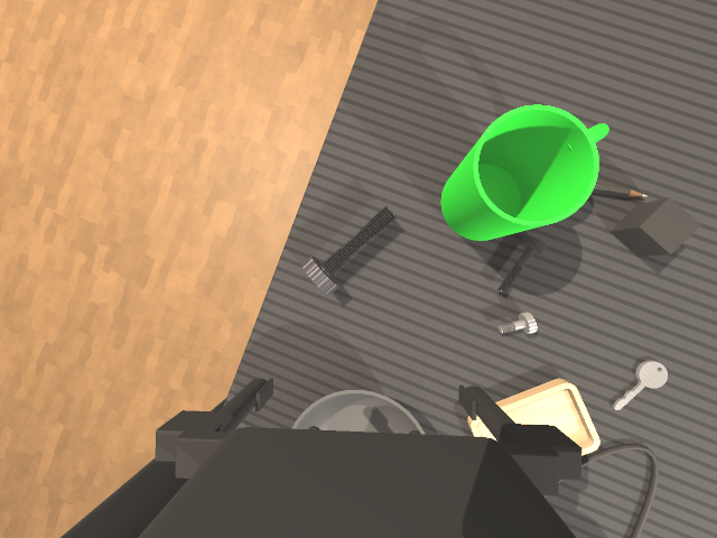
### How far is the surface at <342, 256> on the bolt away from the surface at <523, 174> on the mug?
About 175 mm

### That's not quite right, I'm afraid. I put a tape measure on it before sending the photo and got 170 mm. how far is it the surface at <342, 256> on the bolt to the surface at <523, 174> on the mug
170 mm

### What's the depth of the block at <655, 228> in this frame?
About 236 mm

